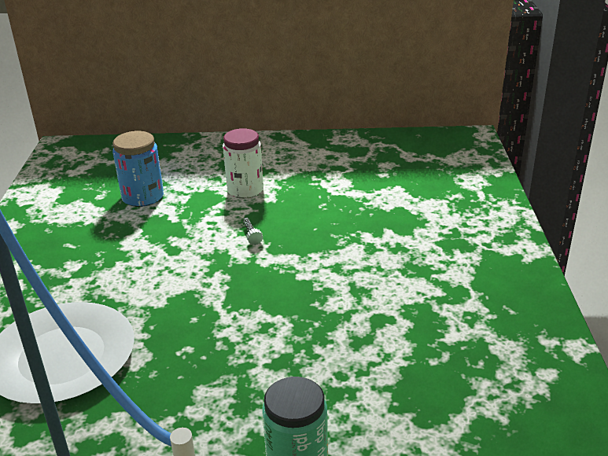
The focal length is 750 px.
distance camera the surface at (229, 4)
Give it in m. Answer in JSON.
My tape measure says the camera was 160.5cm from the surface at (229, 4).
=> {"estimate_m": 1.605}
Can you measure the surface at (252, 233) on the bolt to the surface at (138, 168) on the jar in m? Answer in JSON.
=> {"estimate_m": 0.271}
